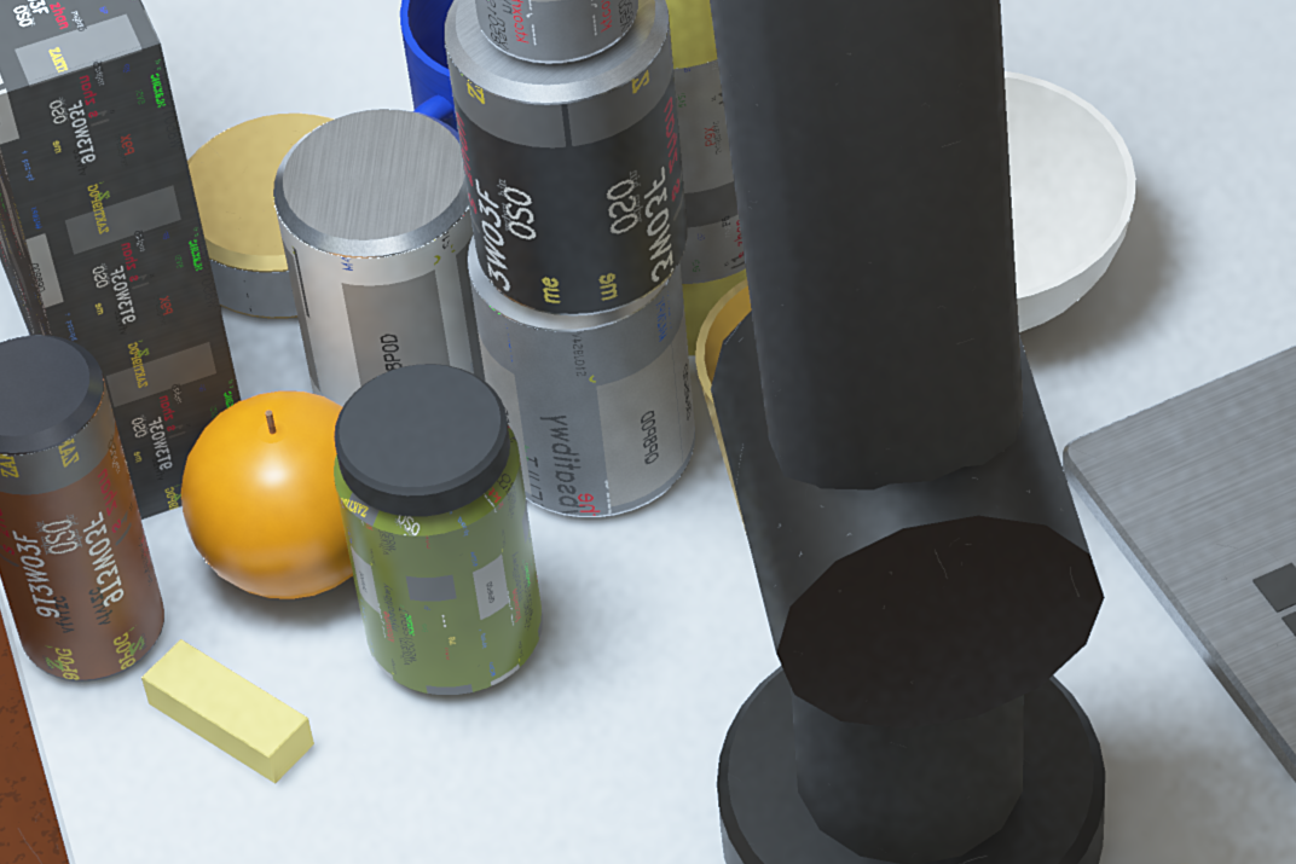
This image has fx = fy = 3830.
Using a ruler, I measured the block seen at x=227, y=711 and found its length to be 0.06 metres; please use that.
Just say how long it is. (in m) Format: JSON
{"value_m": 0.06}
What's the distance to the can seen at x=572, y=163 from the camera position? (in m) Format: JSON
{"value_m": 1.19}
